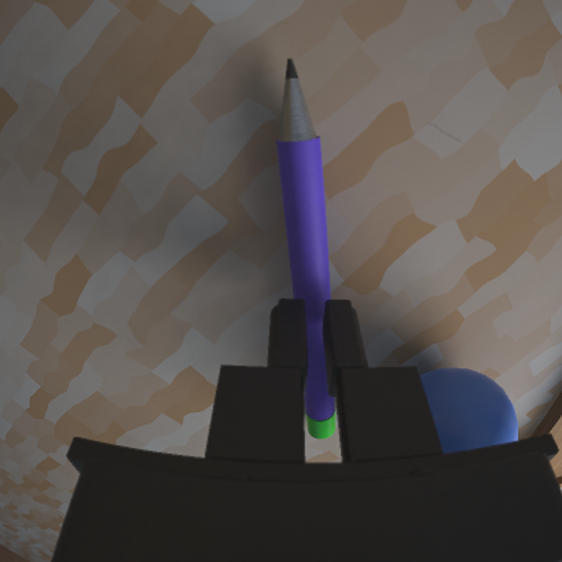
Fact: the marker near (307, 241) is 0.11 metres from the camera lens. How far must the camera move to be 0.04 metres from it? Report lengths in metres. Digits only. 0.07
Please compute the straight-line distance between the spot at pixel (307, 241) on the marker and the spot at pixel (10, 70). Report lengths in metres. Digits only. 0.13
